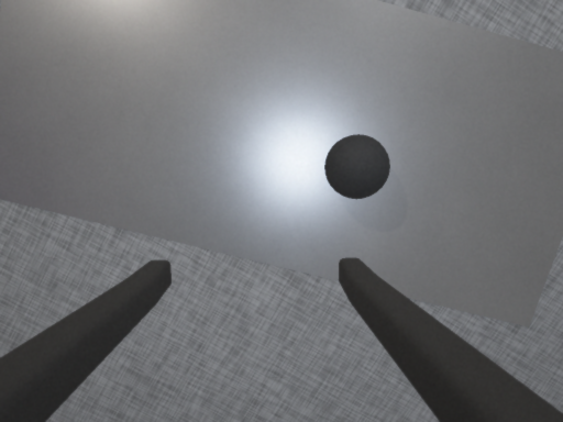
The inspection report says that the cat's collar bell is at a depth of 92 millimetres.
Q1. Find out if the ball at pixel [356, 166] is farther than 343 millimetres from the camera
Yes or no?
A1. no

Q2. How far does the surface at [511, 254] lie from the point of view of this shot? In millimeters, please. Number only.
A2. 368

